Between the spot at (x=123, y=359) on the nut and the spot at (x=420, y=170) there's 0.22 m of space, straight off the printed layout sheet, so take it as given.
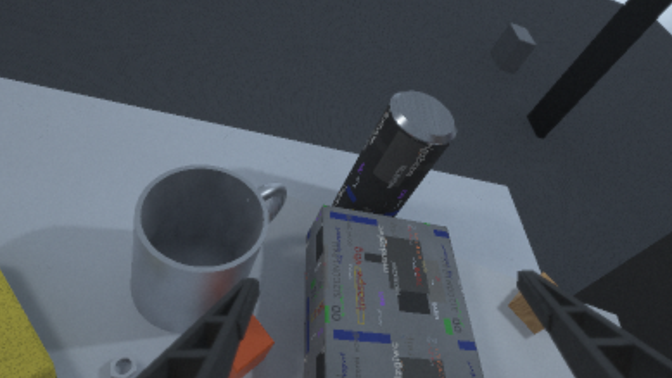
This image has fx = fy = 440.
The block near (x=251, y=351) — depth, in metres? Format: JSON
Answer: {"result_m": 0.27}
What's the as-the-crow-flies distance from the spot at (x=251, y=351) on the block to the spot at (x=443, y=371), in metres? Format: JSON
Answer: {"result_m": 0.12}
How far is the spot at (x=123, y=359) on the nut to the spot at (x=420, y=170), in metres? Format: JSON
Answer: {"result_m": 0.22}
